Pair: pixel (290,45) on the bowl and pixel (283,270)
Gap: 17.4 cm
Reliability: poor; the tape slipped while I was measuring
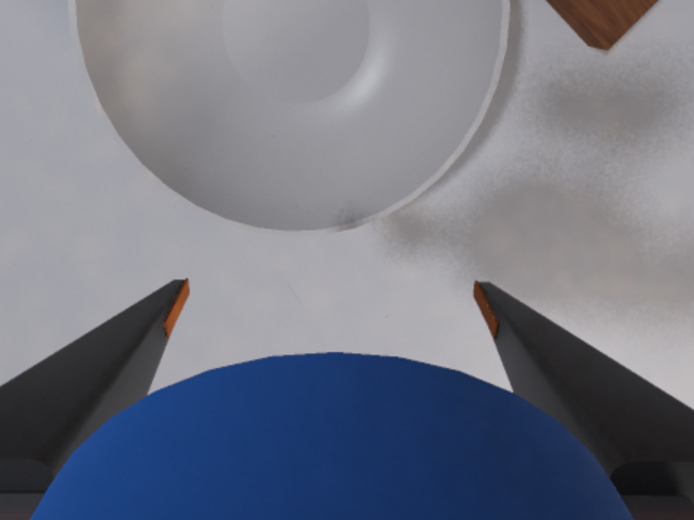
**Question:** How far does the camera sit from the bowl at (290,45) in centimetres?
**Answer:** 27.2 cm

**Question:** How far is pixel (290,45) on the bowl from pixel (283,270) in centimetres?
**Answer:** 12.9 cm

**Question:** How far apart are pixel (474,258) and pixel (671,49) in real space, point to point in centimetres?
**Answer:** 14.9 cm

